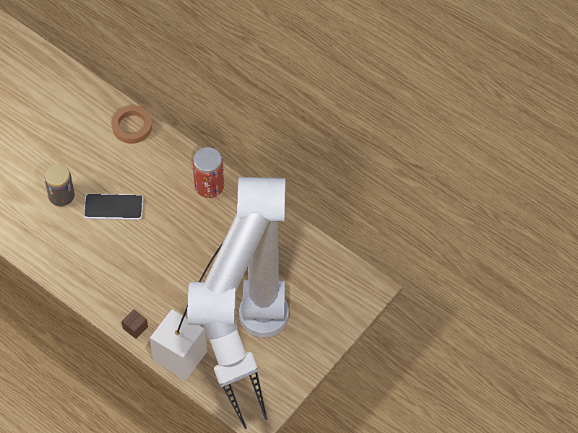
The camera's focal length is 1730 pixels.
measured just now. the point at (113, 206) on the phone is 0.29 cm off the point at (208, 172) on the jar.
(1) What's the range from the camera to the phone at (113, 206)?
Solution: 4.69 metres
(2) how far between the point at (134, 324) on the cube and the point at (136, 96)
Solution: 1.47 metres
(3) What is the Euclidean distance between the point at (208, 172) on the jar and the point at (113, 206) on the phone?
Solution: About 0.29 metres, going by the photo. Is 0.29 cm a typo?
